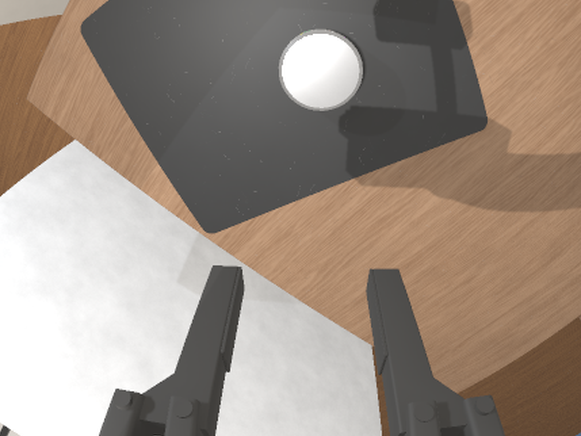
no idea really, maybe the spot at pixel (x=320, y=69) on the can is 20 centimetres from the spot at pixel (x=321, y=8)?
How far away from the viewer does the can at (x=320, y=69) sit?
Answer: 33.7 centimetres.
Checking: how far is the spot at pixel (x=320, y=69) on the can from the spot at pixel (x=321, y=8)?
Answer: 7.2 centimetres.
